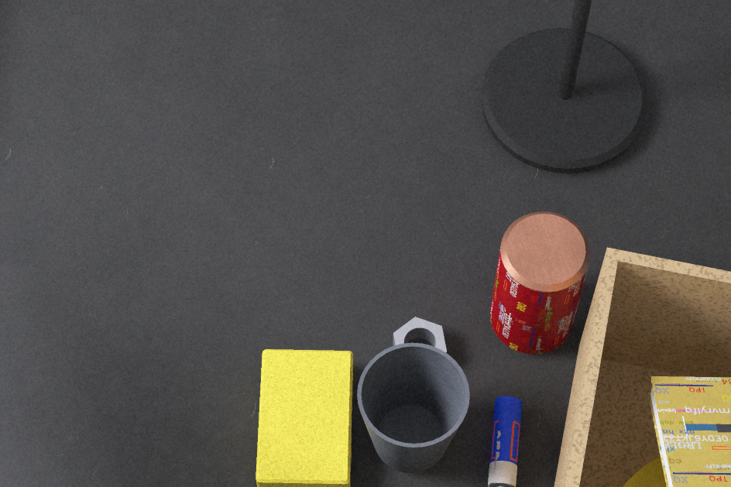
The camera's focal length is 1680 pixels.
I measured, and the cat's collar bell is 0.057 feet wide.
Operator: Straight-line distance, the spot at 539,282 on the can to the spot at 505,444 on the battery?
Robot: 0.4 feet
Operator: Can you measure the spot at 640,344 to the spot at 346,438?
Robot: 0.8 feet
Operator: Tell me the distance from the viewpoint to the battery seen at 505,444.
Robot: 4.2 feet
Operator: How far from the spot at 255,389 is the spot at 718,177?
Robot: 1.4 feet
